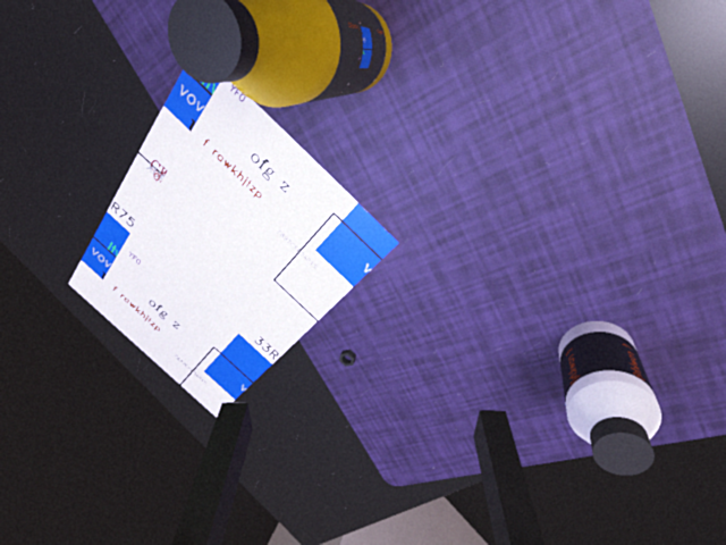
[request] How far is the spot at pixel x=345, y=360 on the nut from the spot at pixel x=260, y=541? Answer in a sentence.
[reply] A straight line from the spot at pixel x=345, y=360 on the nut to the spot at pixel x=260, y=541 would be 1911 mm long.
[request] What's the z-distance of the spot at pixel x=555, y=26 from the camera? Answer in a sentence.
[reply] The spot at pixel x=555, y=26 has a depth from the camera of 273 mm.
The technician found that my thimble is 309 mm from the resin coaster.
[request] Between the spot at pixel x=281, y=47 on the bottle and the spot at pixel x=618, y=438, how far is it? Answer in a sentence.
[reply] The 3D distance between the spot at pixel x=281, y=47 on the bottle and the spot at pixel x=618, y=438 comes to 257 mm.
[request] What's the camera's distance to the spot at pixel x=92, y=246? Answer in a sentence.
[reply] Relative to the camera, the spot at pixel x=92, y=246 sits at a depth of 456 mm.
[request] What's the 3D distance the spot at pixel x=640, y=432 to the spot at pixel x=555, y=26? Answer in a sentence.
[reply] The segment joining the spot at pixel x=640, y=432 and the spot at pixel x=555, y=26 has a length of 235 mm.
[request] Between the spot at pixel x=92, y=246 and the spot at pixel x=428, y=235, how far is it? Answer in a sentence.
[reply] The Euclidean distance from the spot at pixel x=428, y=235 to the spot at pixel x=92, y=246 measures 333 mm.
